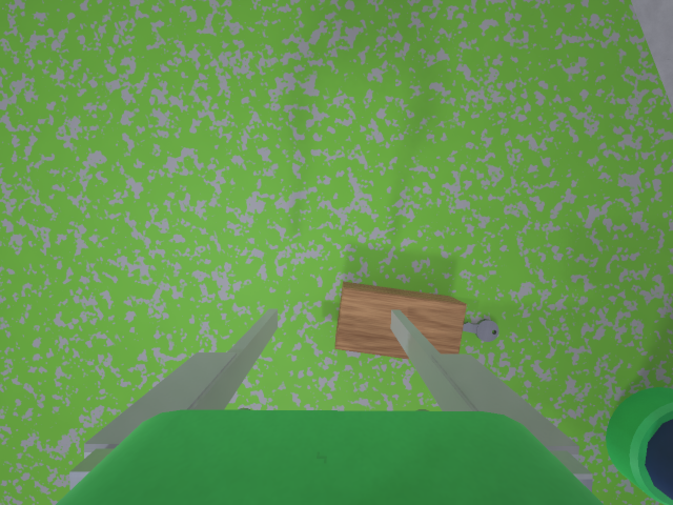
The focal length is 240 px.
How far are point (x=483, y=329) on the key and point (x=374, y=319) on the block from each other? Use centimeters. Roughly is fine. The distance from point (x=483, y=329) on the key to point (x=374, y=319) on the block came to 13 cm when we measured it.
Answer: 13 cm
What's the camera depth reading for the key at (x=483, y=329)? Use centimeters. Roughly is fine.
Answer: 26 cm
